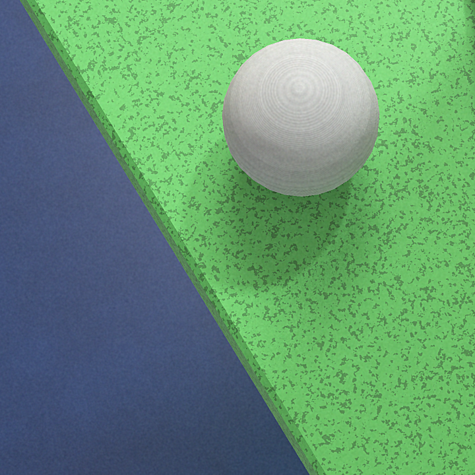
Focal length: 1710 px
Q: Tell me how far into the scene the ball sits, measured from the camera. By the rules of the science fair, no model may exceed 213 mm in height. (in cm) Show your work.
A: Real span ≈ 4.2 cm
Opposite edges: (243, 171), (357, 63)
Apparent span = √((357 - 243)² + (171 - 63)²) = 157 px
Depth = focal length × real span / apparent span = 1710 × 4.2 / 157 = 45.7 cm
